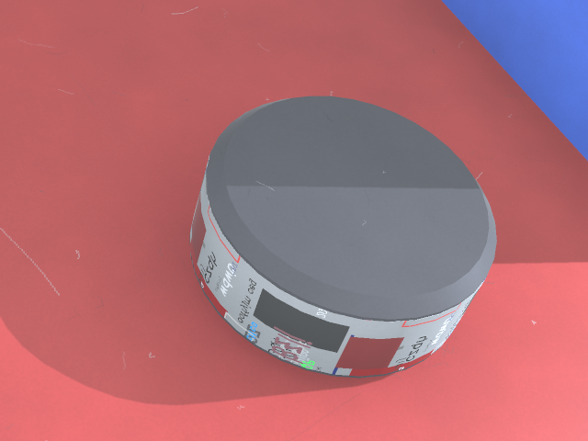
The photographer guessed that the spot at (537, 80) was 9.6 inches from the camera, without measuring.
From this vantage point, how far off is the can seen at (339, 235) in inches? Depth: 10 inches.
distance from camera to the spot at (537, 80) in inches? Approximately 14.8 inches.
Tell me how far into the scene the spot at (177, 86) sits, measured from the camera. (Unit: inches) I'd estimate 13.1 inches.
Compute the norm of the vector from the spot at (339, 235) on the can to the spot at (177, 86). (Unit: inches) Estimated: 4.2 inches.
